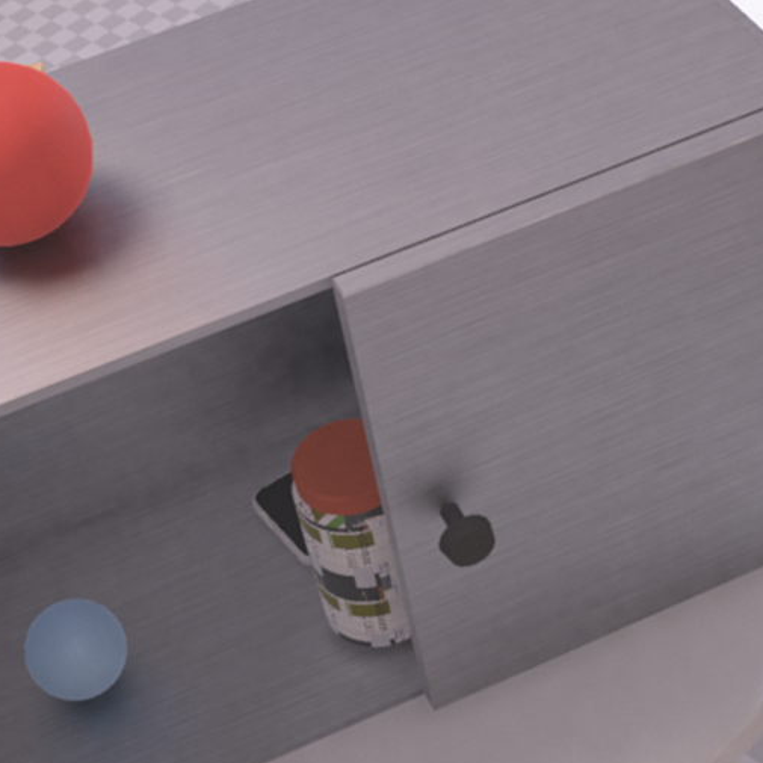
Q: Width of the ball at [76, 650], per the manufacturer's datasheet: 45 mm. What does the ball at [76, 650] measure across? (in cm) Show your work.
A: Real span ≈ 4.5 cm (from the question)
So the width is 4.5 cm.
